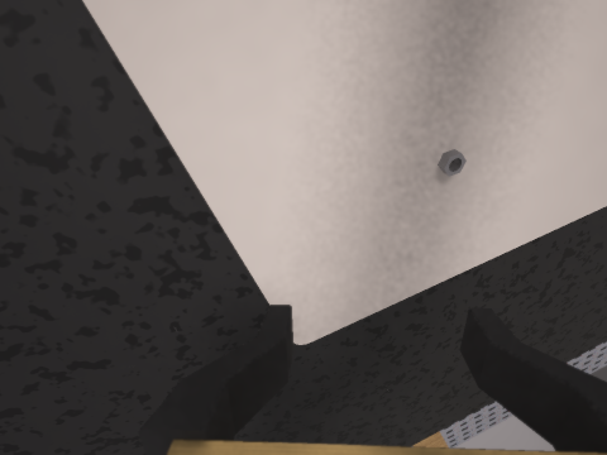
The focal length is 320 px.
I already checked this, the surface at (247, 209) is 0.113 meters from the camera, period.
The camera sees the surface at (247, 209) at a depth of 0.113 meters.
